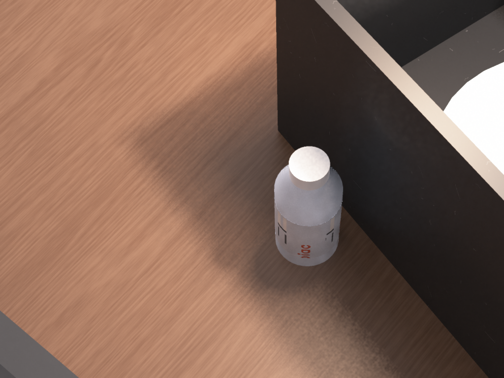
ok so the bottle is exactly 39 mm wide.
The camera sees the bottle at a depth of 612 mm.
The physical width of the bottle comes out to 39 mm.
